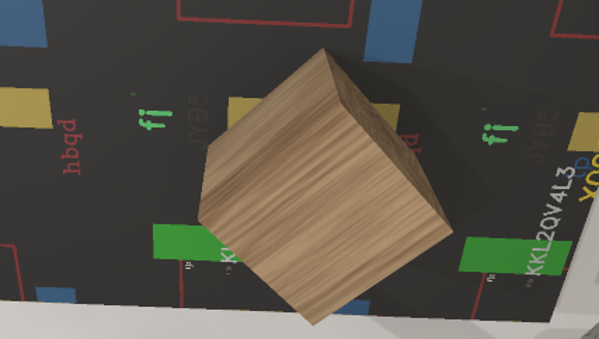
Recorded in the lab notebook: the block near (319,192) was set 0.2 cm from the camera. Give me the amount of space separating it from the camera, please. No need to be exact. About 0.2 m, going by the photo. Is 0.2 cm a typo?
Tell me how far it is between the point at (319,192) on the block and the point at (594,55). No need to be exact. ~0.12 m
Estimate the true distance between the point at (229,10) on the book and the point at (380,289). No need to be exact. ~0.13 m
